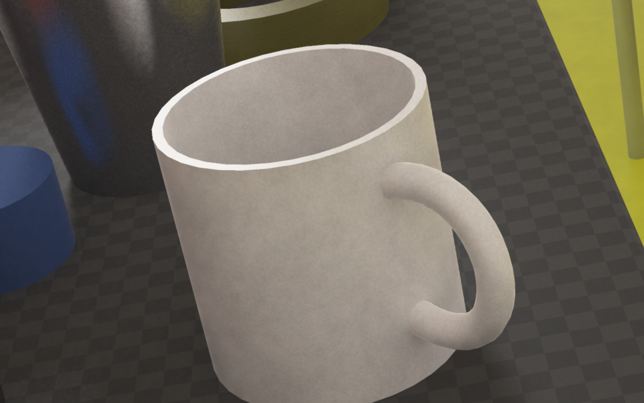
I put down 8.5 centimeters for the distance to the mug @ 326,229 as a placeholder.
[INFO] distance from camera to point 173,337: 48.9 centimeters
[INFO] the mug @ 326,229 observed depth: 41.3 centimeters
